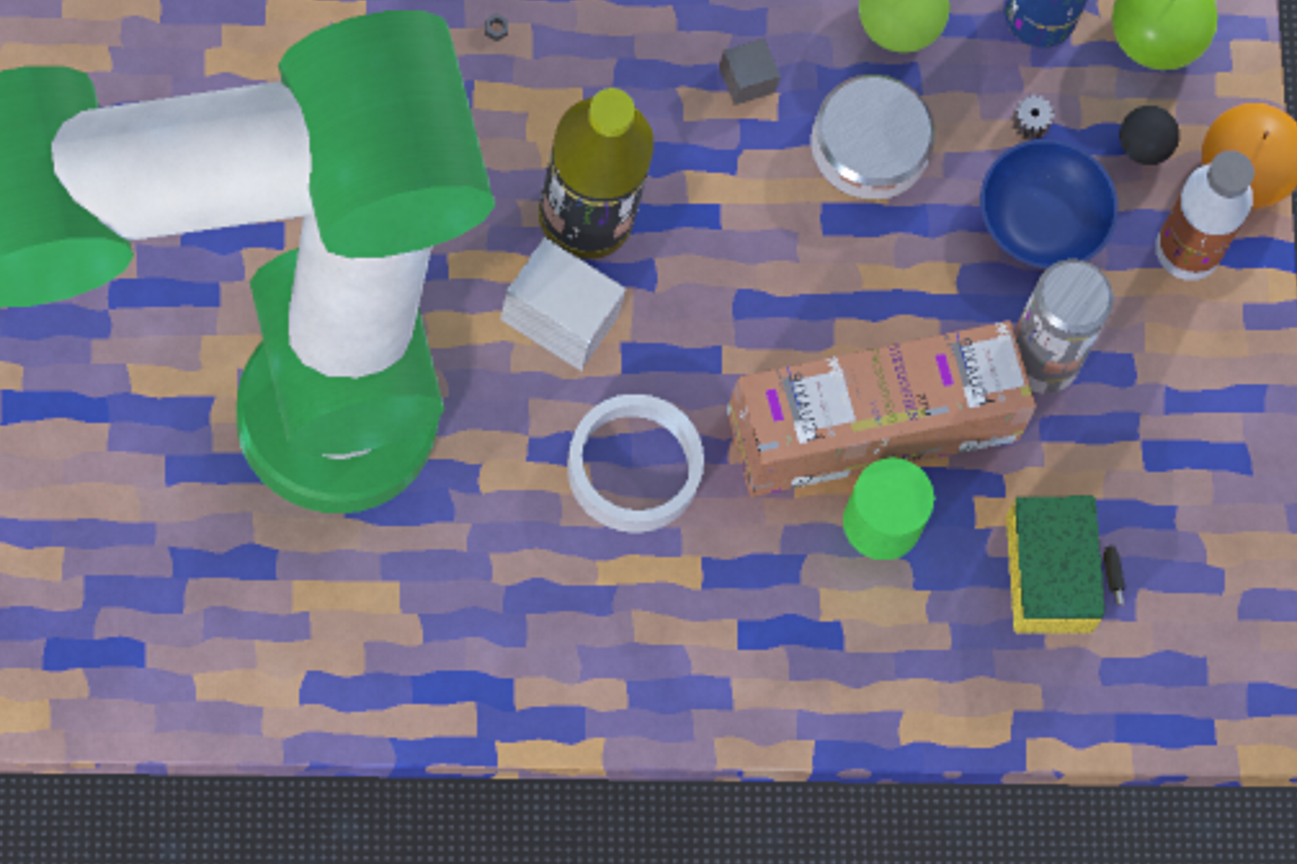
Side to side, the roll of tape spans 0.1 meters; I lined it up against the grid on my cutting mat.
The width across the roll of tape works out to 0.1 meters.
